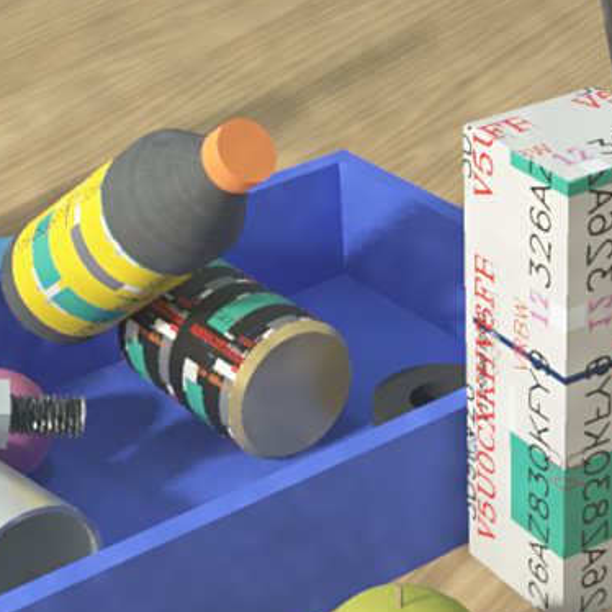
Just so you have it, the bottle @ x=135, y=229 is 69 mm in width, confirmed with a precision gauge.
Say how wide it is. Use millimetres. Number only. 69
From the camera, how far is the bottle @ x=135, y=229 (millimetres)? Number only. 959
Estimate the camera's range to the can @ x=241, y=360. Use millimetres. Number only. 1023
